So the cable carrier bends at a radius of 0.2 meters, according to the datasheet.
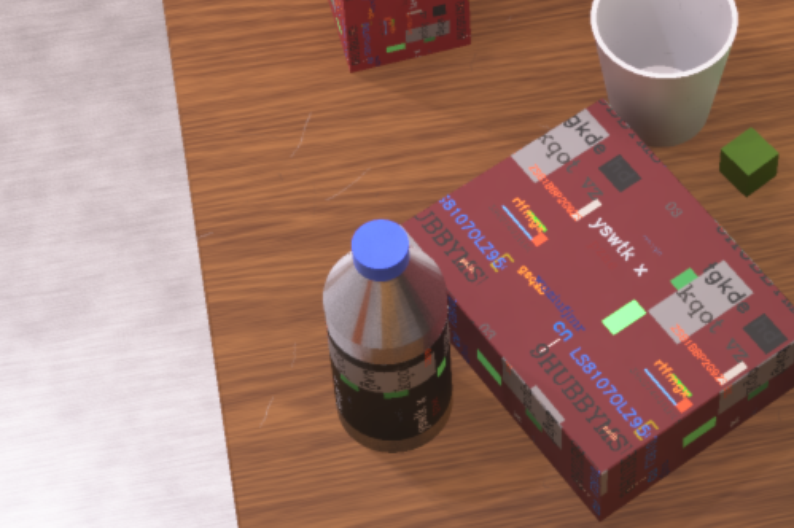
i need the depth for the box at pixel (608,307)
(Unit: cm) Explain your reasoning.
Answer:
Actual size ≈ 20.4 cm
Opposite edges: (492, 167), (718, 439)
Size in the image = √((718 − 492)² + (439 − 167)²) = 354 px
Focal length ≈ 2940 px
Distance from the camera = focal length × actual size ÷ size in the image = 2940 × 20.4 ÷ 354 = 169.4 cm
